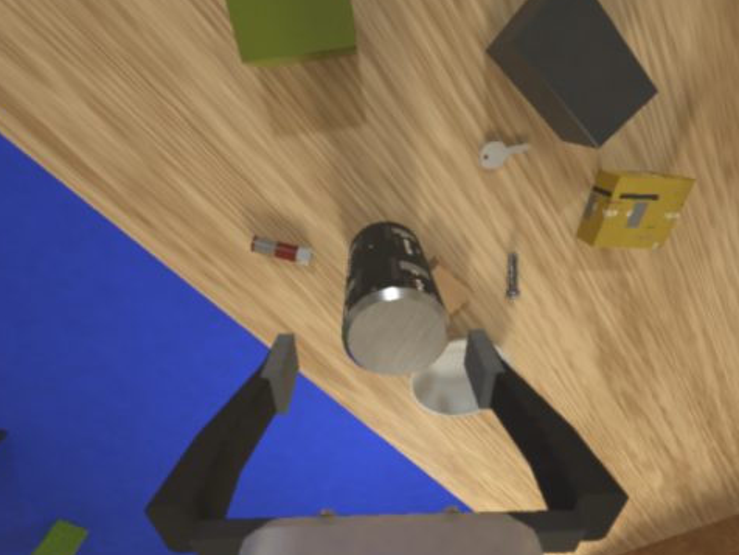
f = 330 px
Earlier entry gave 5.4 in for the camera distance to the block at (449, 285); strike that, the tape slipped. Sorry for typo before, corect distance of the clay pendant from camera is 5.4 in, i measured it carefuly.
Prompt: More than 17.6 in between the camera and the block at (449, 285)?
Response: No.

